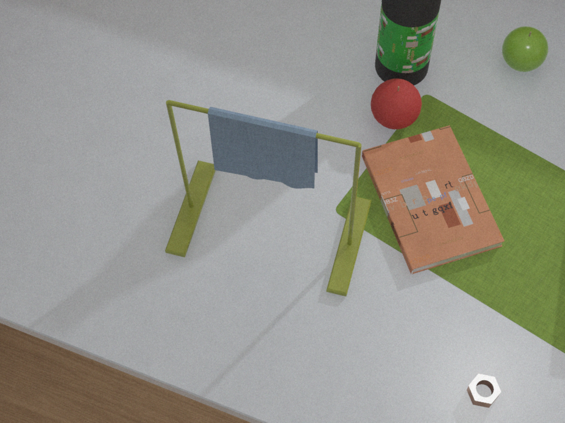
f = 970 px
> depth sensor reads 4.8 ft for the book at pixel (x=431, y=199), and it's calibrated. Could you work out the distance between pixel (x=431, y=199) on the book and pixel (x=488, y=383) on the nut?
1 ft
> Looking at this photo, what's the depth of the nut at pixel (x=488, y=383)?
The camera is 4.4 ft from the nut at pixel (x=488, y=383).
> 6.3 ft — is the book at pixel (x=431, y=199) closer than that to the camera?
Yes
